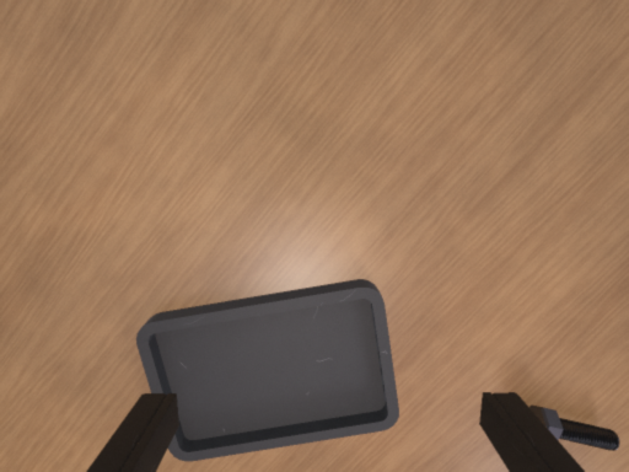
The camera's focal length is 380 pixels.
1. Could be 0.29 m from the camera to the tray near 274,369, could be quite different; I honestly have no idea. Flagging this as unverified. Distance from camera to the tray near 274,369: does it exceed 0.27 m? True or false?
False.
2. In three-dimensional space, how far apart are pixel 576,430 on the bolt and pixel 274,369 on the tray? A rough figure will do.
Roughly 0.15 m.
